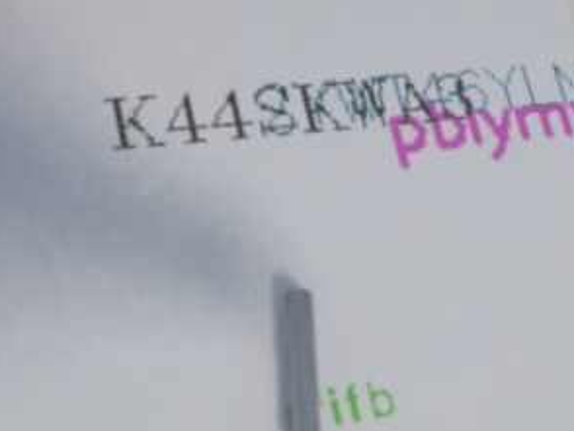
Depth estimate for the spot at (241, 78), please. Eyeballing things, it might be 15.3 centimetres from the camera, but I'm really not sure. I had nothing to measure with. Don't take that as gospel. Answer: 20.7 centimetres
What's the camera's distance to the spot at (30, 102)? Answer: 19.5 centimetres
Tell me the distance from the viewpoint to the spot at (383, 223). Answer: 20.3 centimetres
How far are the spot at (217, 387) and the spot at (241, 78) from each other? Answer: 5.7 centimetres
